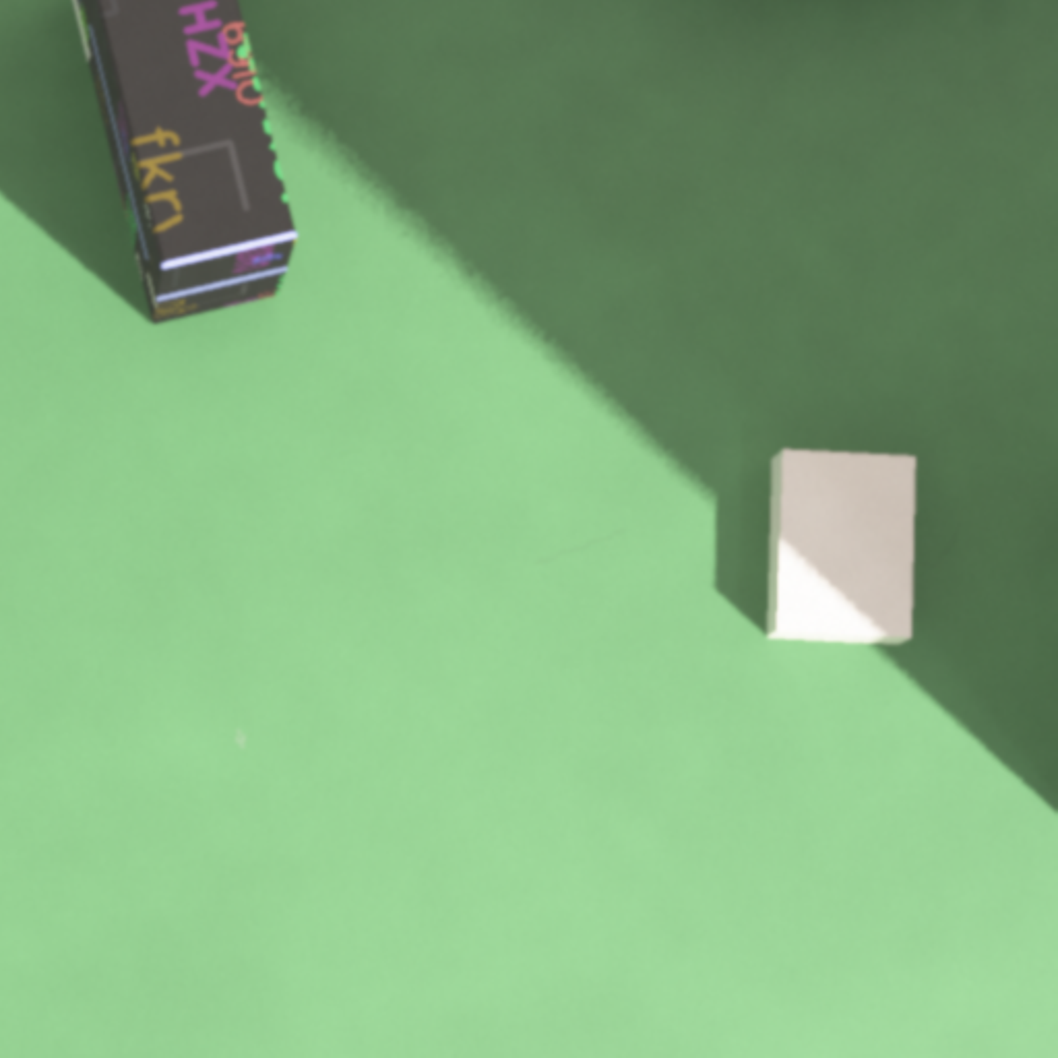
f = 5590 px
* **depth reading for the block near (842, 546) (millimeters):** 1201
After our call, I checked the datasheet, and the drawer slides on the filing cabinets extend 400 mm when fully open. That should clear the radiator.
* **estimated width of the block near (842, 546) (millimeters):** 30
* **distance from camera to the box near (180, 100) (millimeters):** 1151
